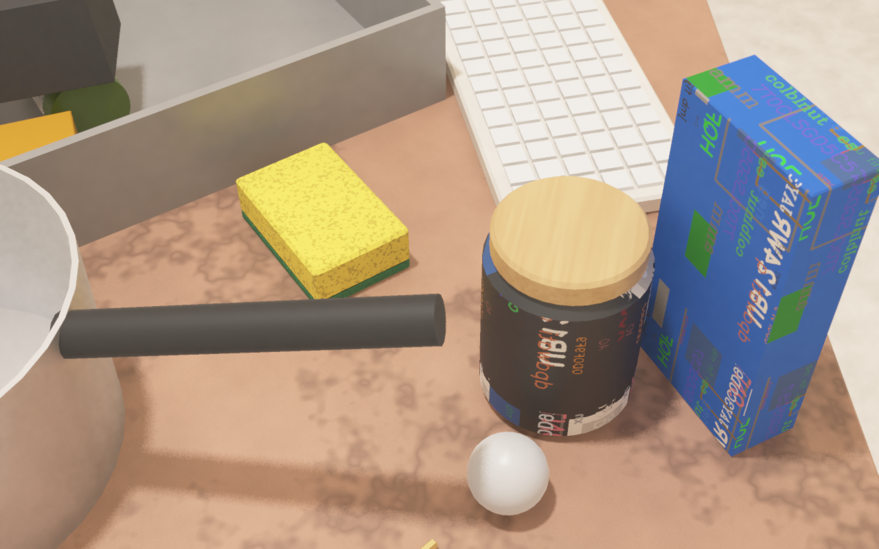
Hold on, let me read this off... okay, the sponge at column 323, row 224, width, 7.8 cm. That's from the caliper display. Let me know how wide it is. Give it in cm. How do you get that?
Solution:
Real size ≈ 7.8 cm, as given
No estimate is needed, so the answer is 7.8 cm.
